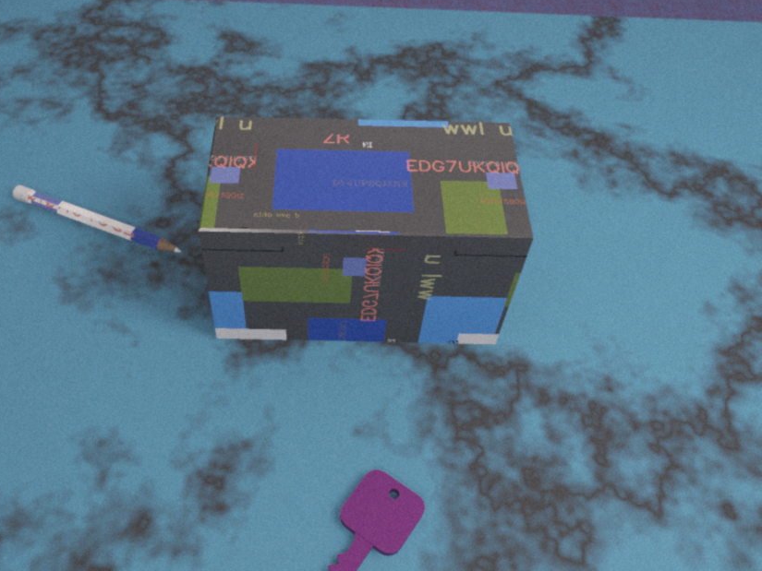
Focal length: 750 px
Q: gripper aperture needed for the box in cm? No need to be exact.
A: 12 cm wide.
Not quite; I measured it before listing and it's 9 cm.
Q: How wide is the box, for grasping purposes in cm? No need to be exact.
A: 9 cm wide.
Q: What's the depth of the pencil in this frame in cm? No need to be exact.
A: The depth is 27 cm.
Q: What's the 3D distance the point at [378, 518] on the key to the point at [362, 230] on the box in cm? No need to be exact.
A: 8 cm
